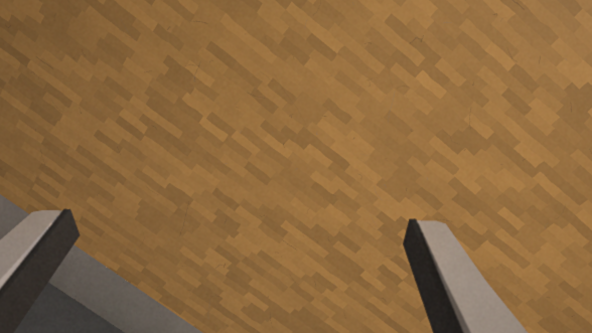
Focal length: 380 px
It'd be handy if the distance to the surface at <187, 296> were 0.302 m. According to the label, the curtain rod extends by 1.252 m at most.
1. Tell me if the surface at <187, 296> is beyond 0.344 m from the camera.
yep
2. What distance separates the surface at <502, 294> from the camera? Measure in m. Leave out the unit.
0.389
